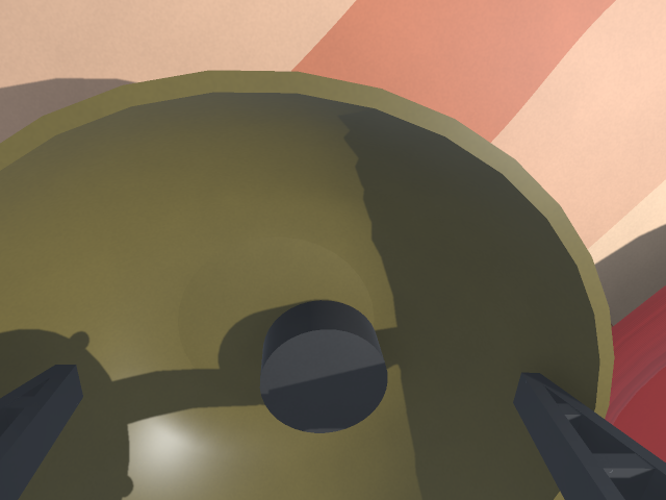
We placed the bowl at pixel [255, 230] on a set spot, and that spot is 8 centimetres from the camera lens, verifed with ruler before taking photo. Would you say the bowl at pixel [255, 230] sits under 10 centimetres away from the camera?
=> Yep
